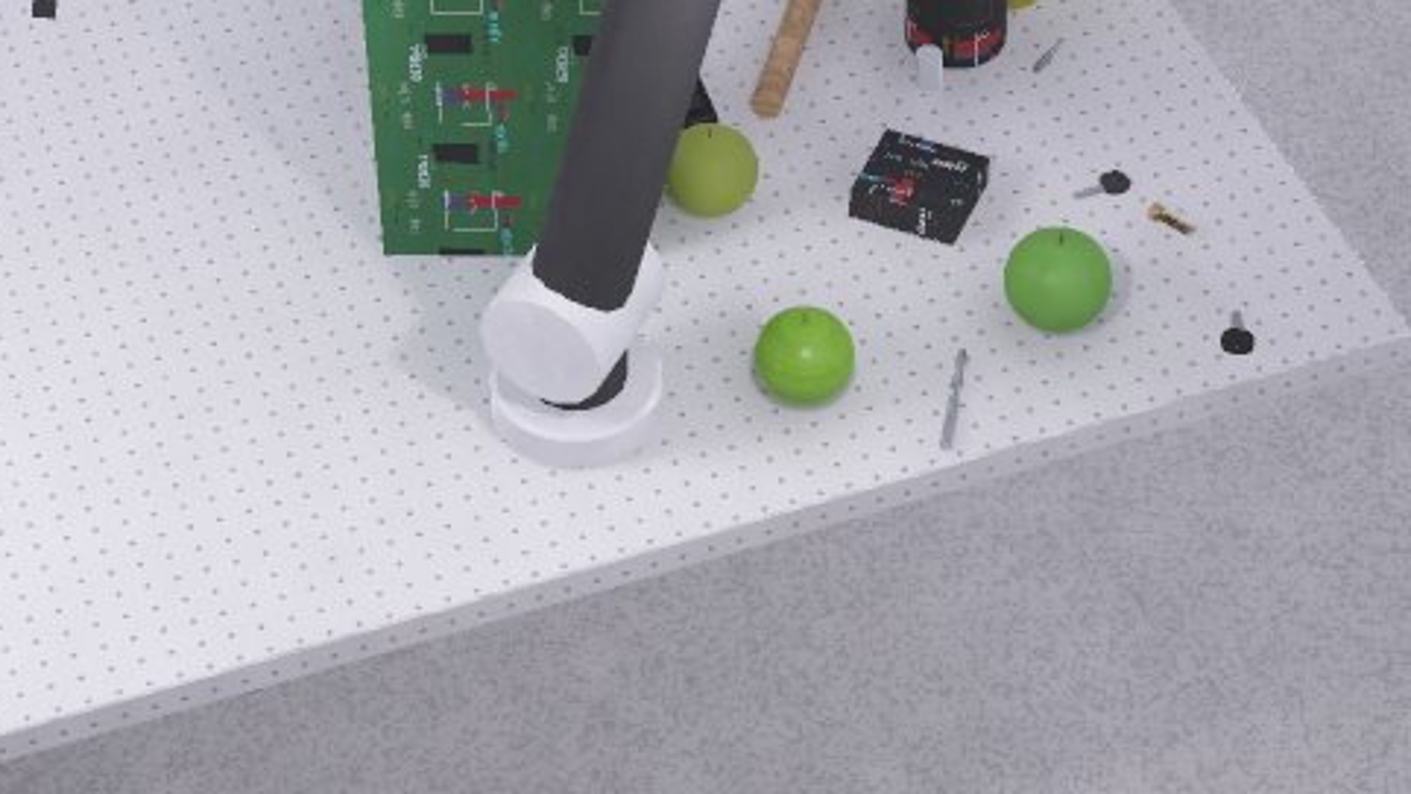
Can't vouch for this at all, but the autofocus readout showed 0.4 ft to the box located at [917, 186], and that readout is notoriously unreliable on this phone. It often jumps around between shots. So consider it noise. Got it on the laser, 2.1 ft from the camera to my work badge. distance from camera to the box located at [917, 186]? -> 9.6 ft.
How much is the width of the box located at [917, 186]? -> 0.3 ft.
